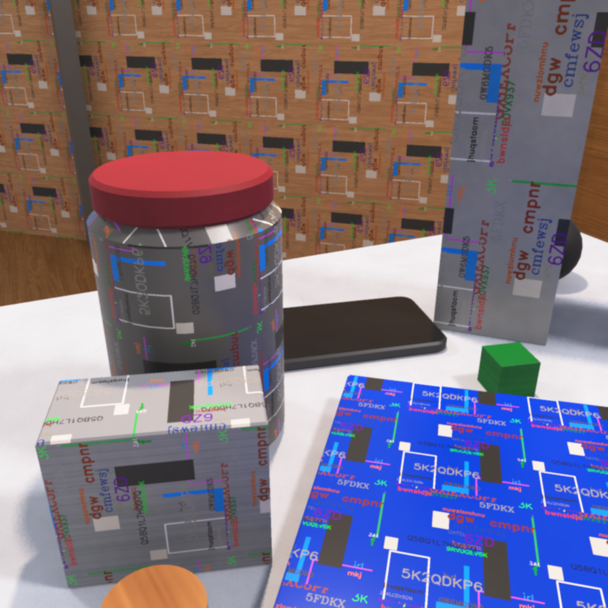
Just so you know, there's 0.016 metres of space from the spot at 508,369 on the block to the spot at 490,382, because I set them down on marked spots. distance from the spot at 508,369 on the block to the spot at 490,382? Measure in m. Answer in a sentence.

As the crow flies, the spot at 508,369 on the block to the spot at 490,382 is 0.016 metres.

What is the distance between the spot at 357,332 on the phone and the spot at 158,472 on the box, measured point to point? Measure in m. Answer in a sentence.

From the spot at 357,332 on the phone to the spot at 158,472 on the box it is 0.202 metres.

